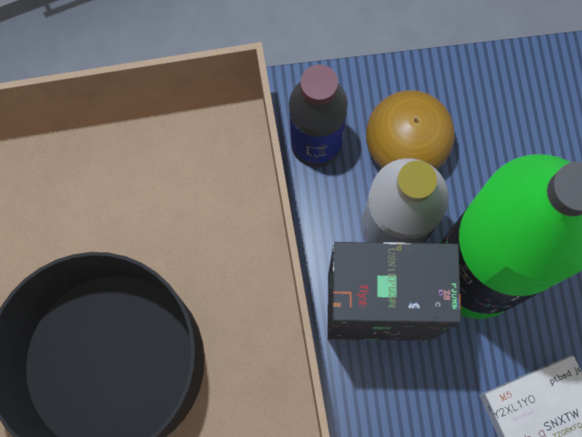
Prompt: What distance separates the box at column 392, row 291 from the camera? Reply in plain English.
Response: 647 mm from the camera.

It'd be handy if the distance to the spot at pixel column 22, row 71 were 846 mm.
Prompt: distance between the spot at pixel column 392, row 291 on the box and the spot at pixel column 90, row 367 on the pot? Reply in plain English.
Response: I get 306 mm.

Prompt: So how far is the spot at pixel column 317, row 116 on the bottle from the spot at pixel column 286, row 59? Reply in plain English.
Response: I get 917 mm.

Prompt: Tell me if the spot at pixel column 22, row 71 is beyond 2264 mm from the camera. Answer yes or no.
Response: no

